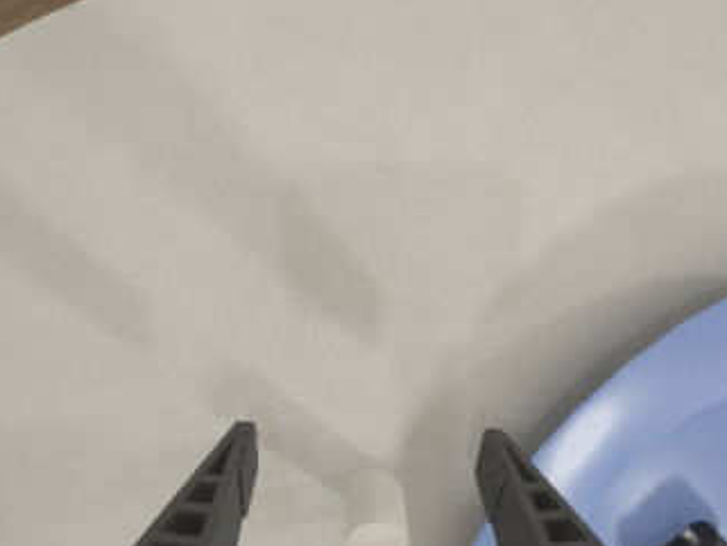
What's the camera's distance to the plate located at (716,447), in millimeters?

172 mm

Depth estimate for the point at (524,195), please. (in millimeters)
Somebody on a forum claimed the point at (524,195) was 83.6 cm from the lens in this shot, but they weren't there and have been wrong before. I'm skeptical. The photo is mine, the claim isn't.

144 mm

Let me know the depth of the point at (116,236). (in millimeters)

141 mm

